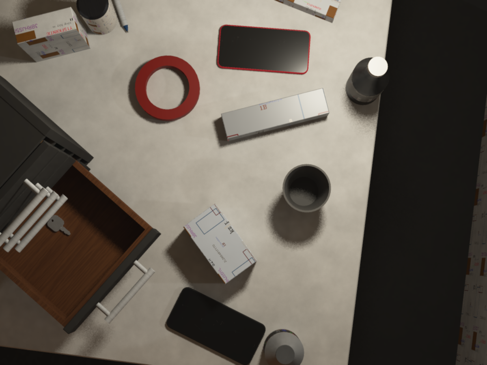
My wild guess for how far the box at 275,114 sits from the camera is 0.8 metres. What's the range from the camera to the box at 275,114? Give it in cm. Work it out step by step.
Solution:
Real size ≈ 17.8 cm
Opposite edges: (224, 127), (326, 101)
Size in pixels = sqrt((326 - 224)^2 + (127 - 101)^2) = 105 px
Focal length ≈ 1170 px
Distance = focal length * real size / size in pixels = 1170 * 17.8 / 105 = 198.3 cm
